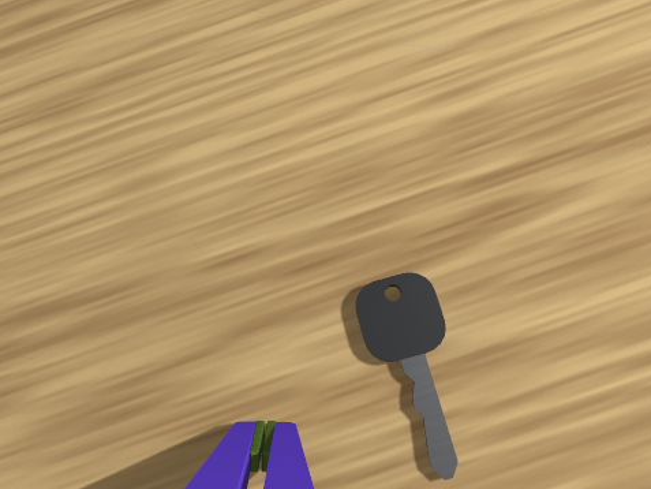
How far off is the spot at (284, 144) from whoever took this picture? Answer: 14.7 cm
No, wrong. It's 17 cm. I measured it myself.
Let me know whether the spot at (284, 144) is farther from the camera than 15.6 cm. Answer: yes
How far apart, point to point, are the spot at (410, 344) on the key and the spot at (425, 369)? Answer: 0.8 cm
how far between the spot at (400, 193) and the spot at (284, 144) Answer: 3.9 cm
